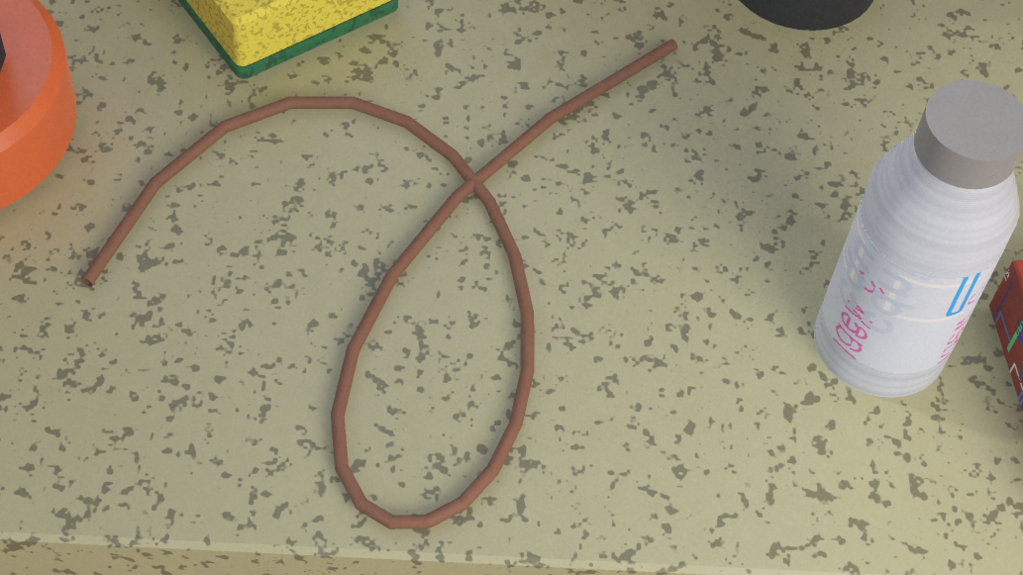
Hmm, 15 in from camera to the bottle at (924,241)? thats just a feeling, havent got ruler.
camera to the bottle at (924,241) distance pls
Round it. ~20 in.
